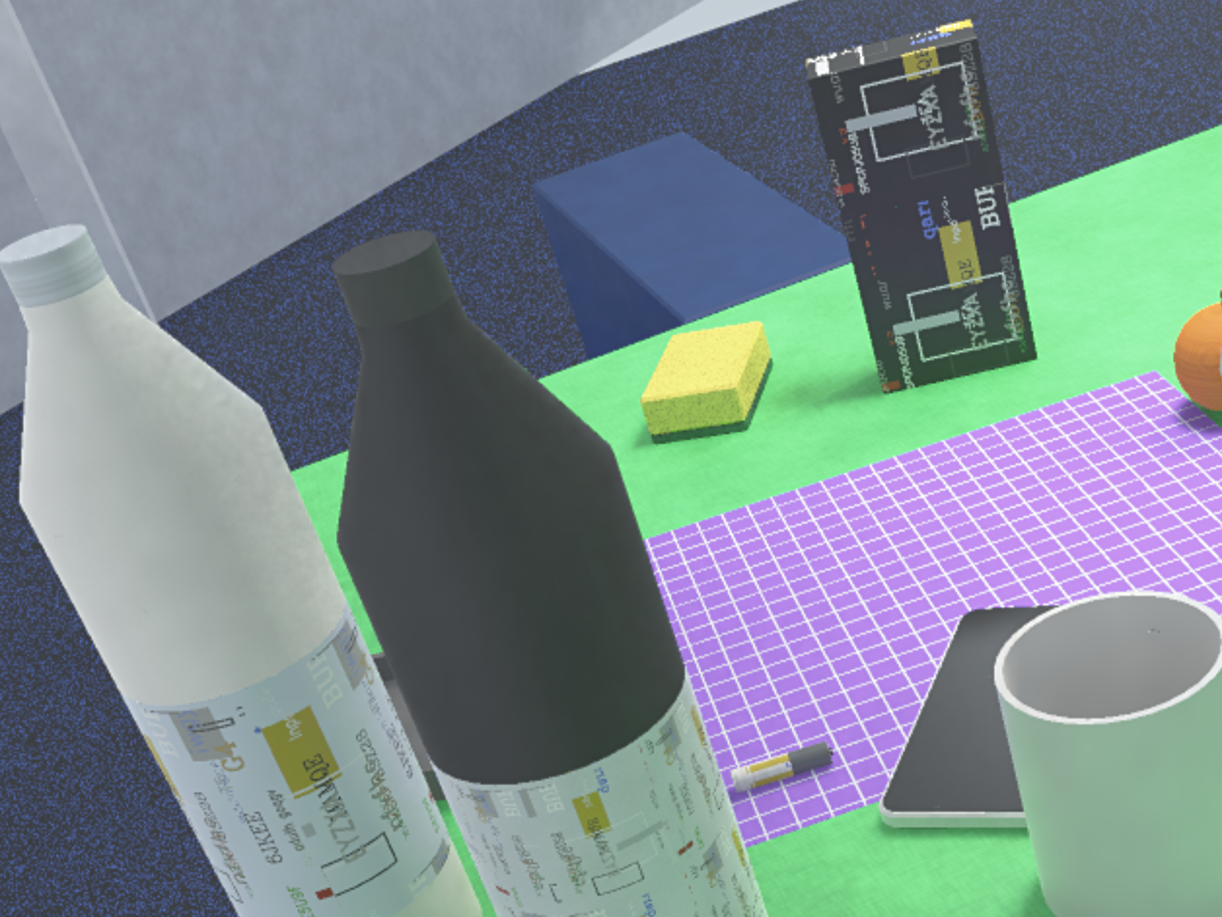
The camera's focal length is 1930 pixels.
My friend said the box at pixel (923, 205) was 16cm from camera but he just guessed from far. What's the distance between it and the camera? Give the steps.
Actual size ≈ 9.4 cm
Edge pixels: (842, 227), (1005, 189)
Apparent size = √((1005 − 842)² + (227 − 189)²) = 167 px
Depth = focal length × actual size ÷ apparent size = 1930 × 9.4 ÷ 167 = 108.6 cm
